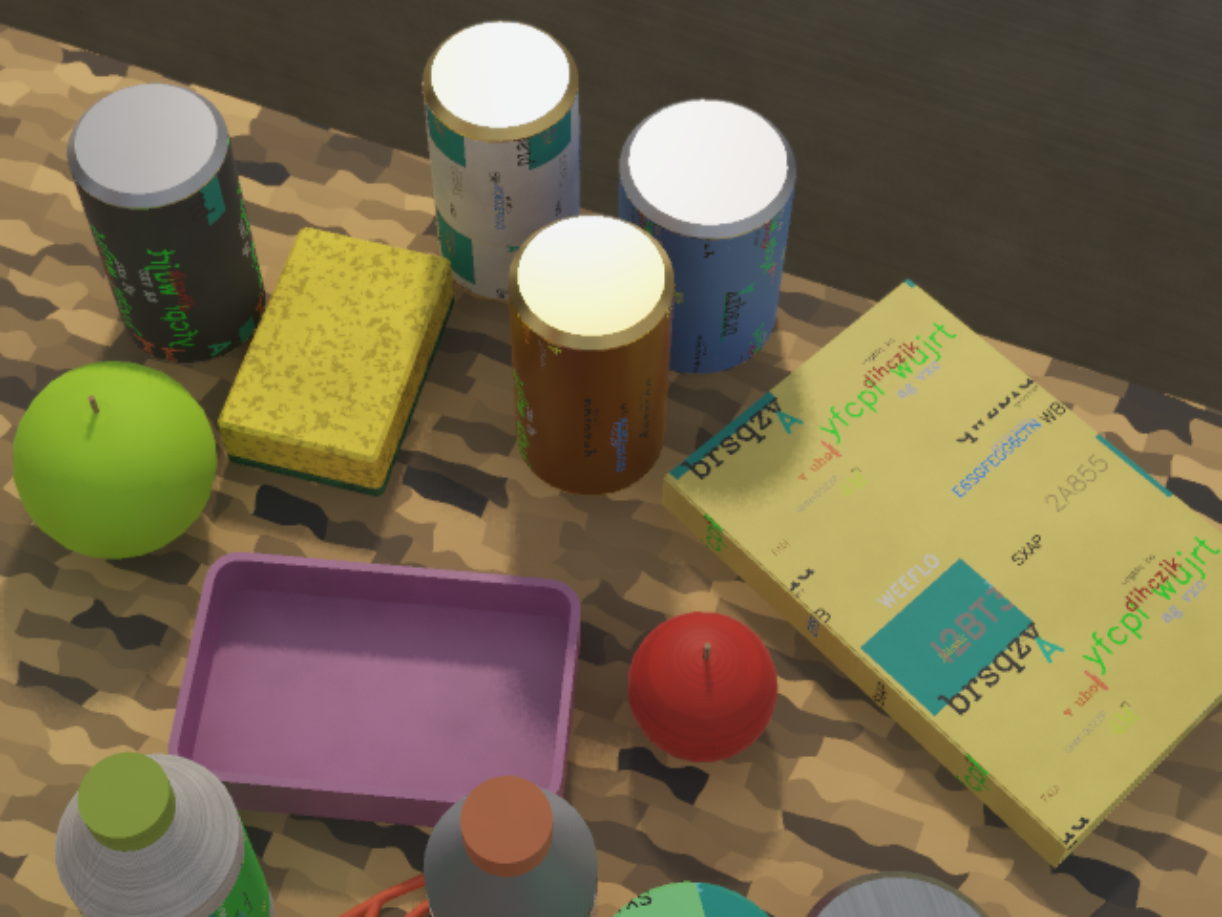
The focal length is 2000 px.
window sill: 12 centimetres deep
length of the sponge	11 centimetres
